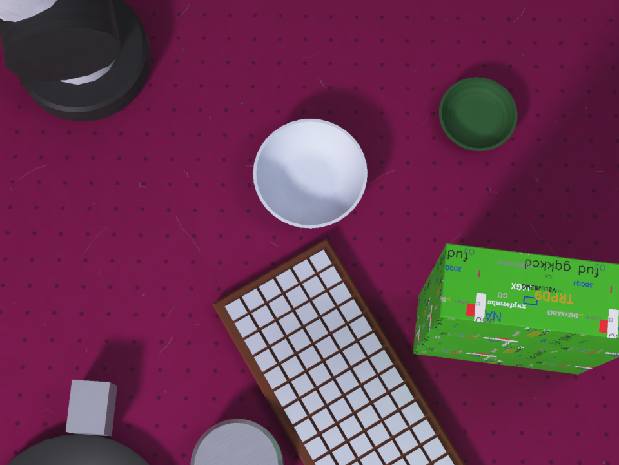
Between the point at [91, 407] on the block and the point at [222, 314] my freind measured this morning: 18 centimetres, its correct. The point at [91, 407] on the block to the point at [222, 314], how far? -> I get 18 centimetres.
